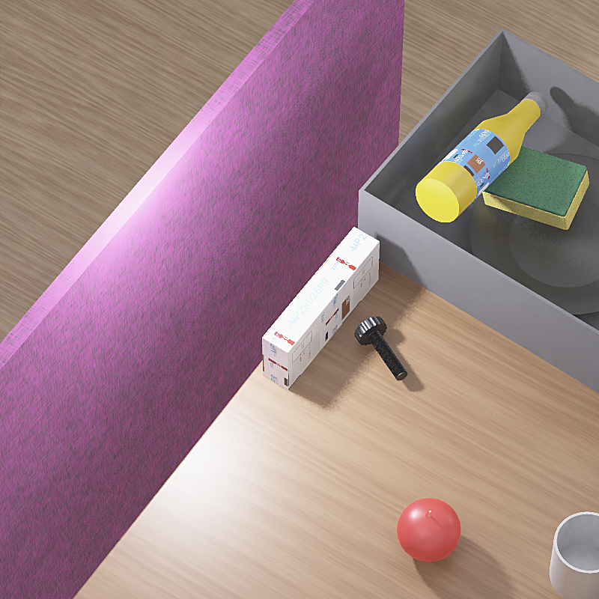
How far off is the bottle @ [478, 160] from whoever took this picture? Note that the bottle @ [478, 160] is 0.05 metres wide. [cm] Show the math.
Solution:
True size = 5.0 cm (from the question)
Edge pixels: (466, 137), (501, 172)
Size in the image = √((501 − 466)² + (172 − 137)²) = 49 px
Focal length ≈ 3000 px
Distance from the camera = focal length × true size ÷ size in the image = 3000 × 5.0 ÷ 49 = 306.1 cm
